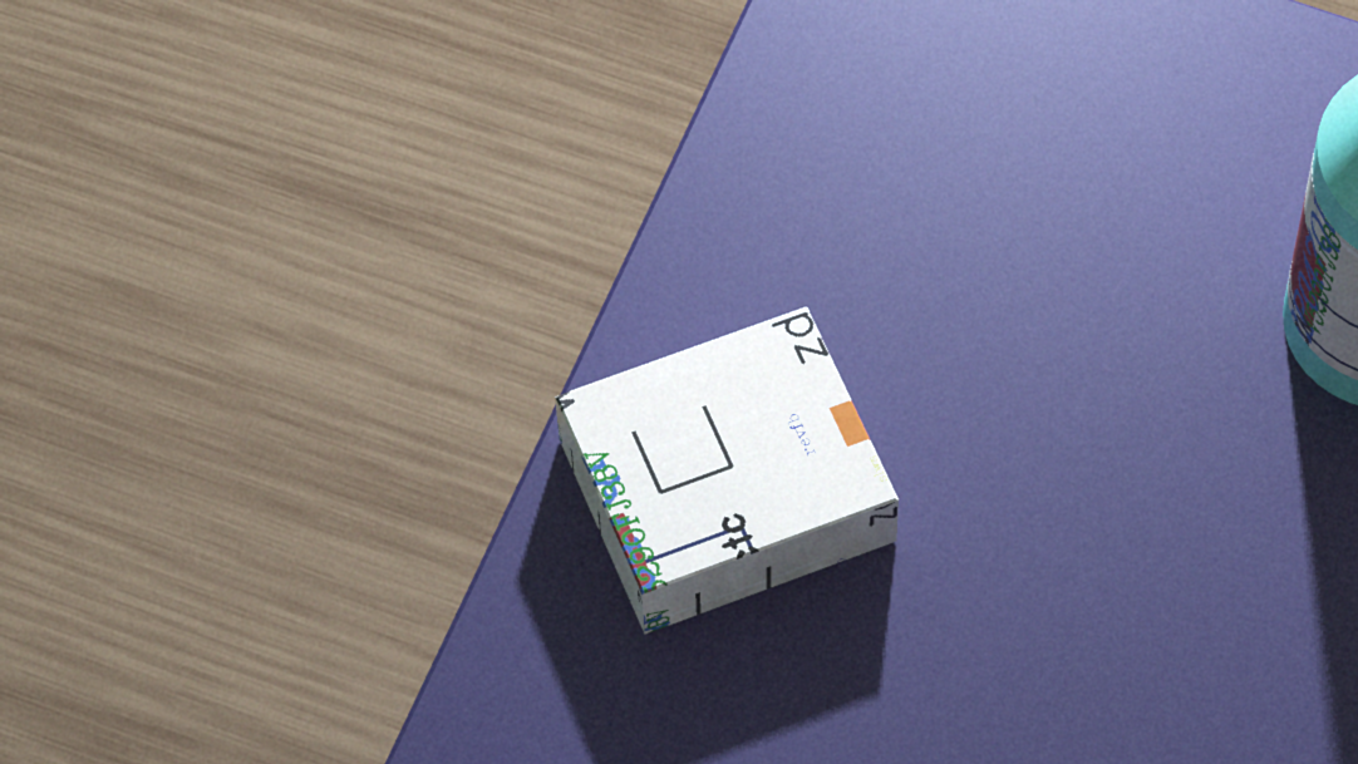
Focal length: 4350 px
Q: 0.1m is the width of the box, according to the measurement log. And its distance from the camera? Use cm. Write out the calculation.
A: Real size ≈ 10.0 cm (as stated)
Edge pixels: (594, 517), (859, 419)
Size in pixels = √((859 − 594)² + (517 − 419)²) = 283 px
Depth = focal length × real size ÷ size in pixels = 4350 × 10.0 ÷ 283 = 153.7 cm
